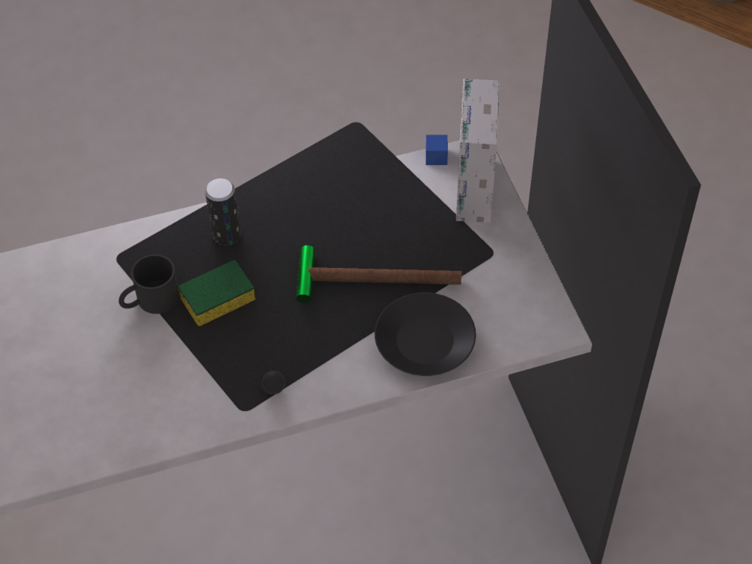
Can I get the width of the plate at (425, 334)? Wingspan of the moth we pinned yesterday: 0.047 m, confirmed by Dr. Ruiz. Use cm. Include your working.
Distance from the camera ≈ 244.2 cm
Edge pixels: (374, 334), (475, 334)
Apparent span = 475 - 374 = 101 px
Focal length ≈ 1410 px
Real span = distance from the camera × apparent span / focal length = 244.2 × 101 / 1410 = 17.5 cm
